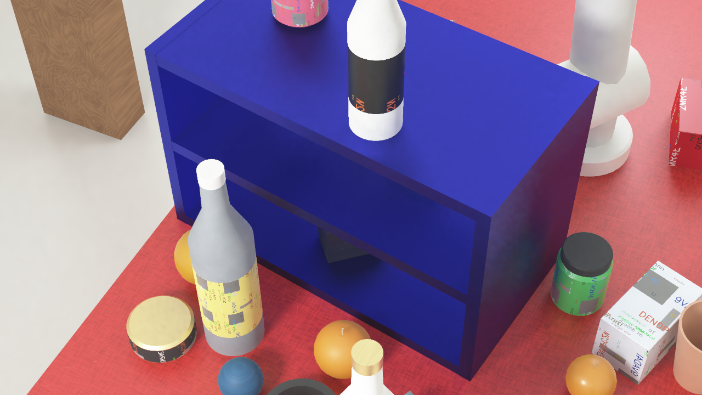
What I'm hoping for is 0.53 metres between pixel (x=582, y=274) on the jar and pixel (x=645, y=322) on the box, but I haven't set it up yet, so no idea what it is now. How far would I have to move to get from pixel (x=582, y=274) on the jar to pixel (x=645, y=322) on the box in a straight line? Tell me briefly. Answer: approx 0.09 metres
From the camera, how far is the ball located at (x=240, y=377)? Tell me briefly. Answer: About 1.3 metres from the camera.
